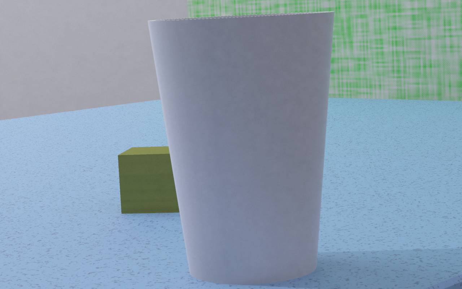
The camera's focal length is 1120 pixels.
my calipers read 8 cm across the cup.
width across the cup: 8 cm.
